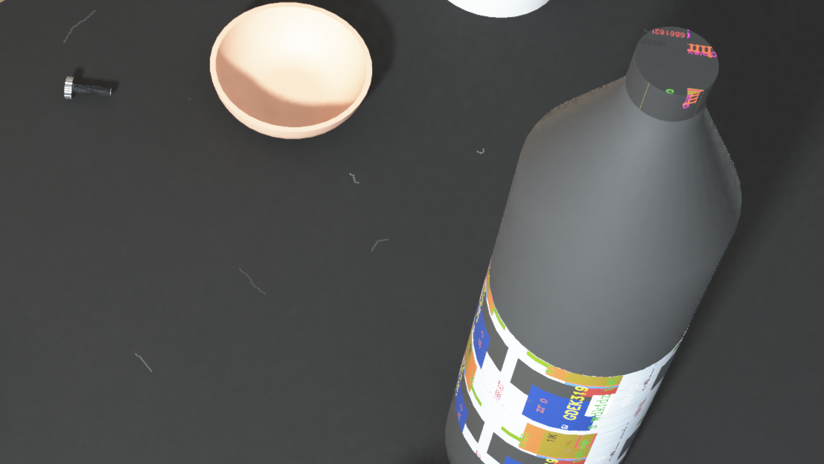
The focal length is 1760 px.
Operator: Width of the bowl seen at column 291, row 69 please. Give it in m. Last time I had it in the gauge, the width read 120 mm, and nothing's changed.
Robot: 0.12
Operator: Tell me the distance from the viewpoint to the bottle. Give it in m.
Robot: 0.907
